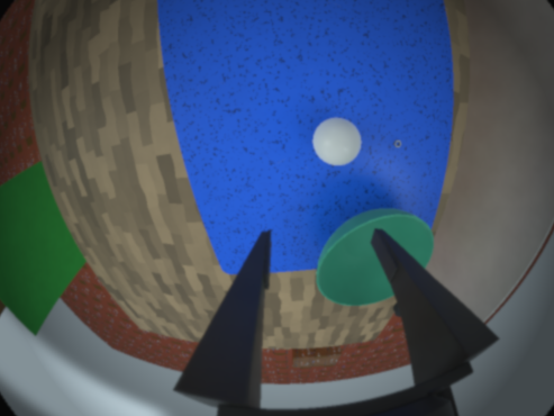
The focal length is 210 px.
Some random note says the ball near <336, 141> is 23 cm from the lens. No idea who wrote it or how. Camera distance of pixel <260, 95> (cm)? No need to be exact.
23

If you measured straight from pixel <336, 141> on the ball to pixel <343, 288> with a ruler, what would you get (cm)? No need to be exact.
26

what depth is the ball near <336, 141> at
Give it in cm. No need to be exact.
20

